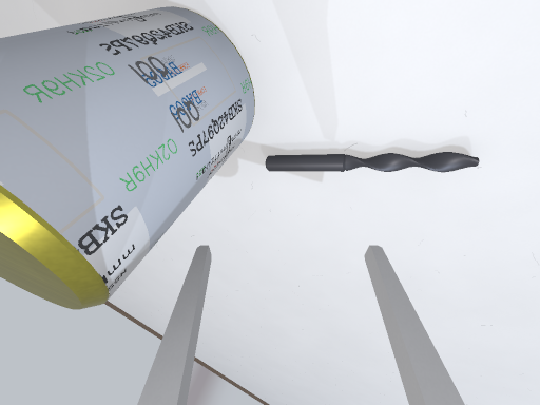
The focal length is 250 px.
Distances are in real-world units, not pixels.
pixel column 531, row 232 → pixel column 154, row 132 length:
18 centimetres
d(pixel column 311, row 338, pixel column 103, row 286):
30 centimetres
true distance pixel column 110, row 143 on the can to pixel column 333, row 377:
44 centimetres
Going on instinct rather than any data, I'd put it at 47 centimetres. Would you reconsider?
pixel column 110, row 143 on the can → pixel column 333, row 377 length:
44 centimetres
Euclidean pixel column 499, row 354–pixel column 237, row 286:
24 centimetres
